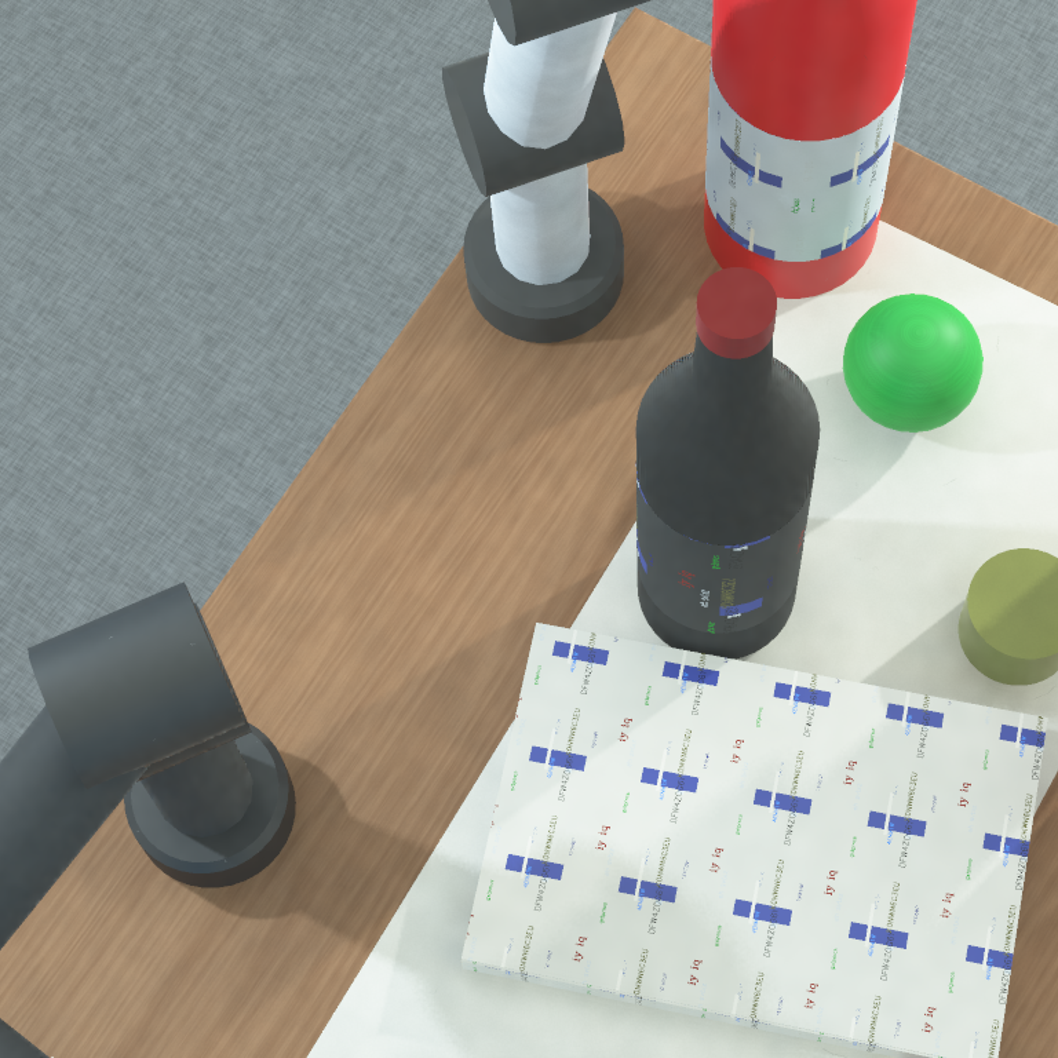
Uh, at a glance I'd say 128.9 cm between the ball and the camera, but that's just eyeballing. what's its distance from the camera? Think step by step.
True span ≈ 6.5 cm
Endpoints: (843, 362), (982, 362)
Apparent span = 982 − 843 = 139 px
Focal length ≈ 2610 px
Distance = focal length × true span ÷ apparent span = 2610 × 6.5 ÷ 139 = 122.1 cm
